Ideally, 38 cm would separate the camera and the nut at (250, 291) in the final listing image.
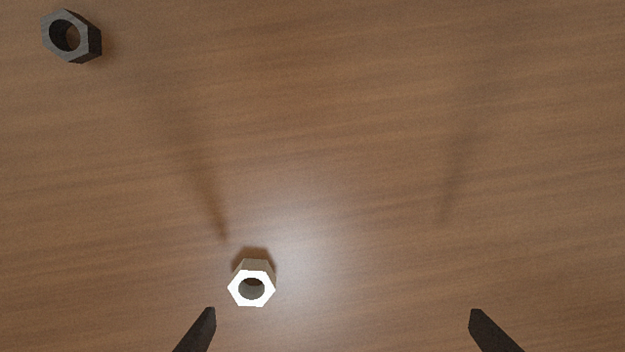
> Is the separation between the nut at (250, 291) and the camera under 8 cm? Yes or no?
no
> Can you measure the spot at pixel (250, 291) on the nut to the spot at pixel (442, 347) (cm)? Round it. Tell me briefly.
Around 10 cm, point to point.
